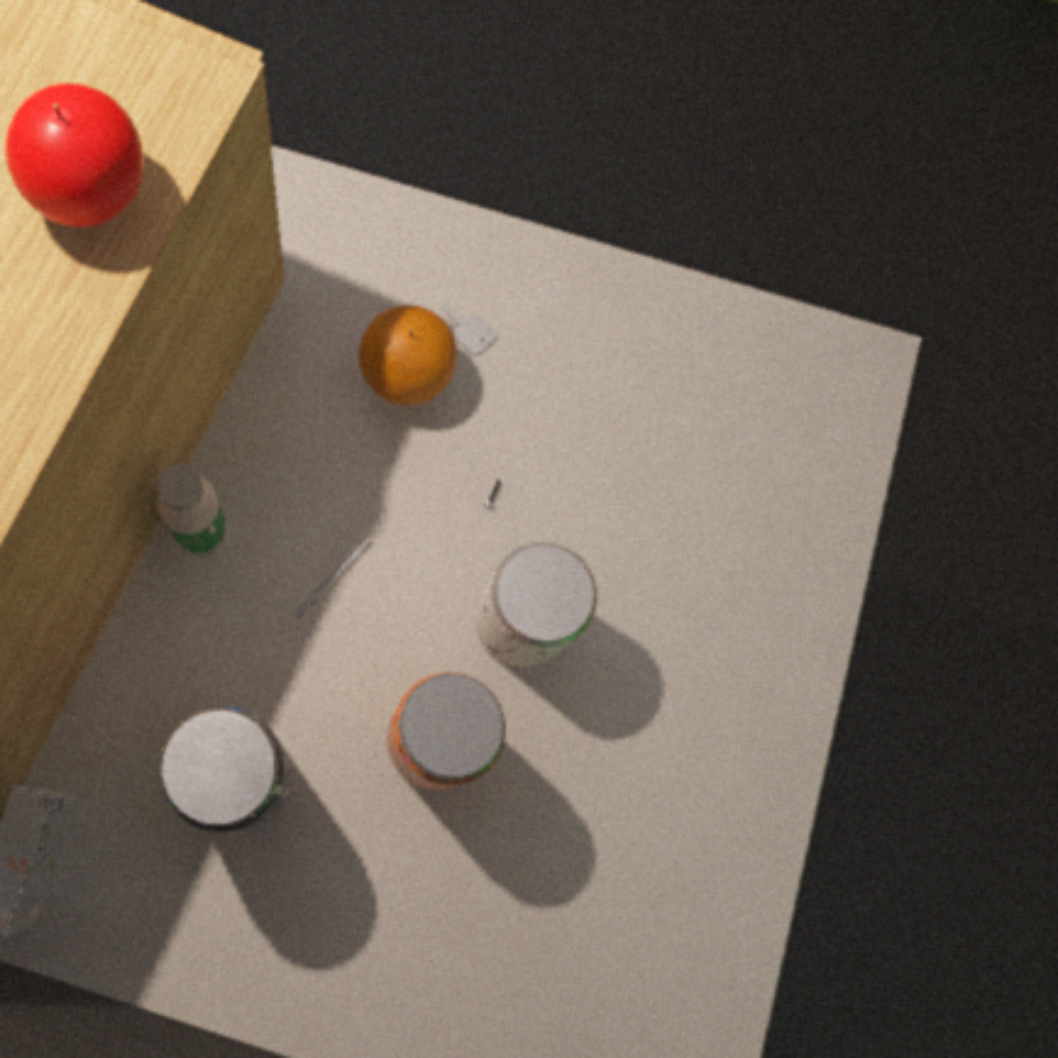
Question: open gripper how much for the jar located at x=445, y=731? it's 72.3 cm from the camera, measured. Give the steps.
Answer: Distance from the camera ≈ 72.3 cm (your figure)
Endpoints: (389, 730), (504, 730)
Size in the image = 504 − 389 = 115 px
Focal length ≈ 1120 px
Real size = distance from the camera × size in the image / focal length = 72.3 × 115 / 1120 = 7.4 cm
